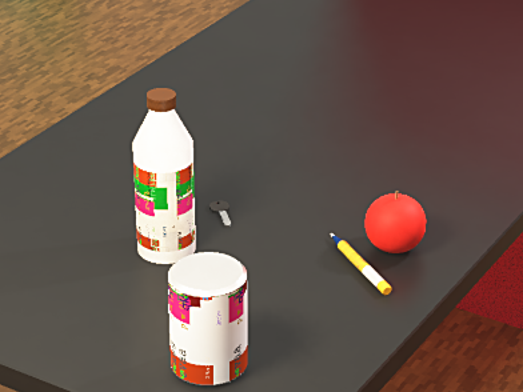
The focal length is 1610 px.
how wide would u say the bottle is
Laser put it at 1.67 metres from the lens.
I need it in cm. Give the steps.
Depth = 167.0 cm (your figure)
Edge pixels: (135, 176), (192, 175)
Size in the image = sqrt((192 - 135)^2 + (176 - 175)^2) = 57 px
Physical size = depth * size in the image / focal length = 167.0 * 57 / 1610 = 5.9 cm
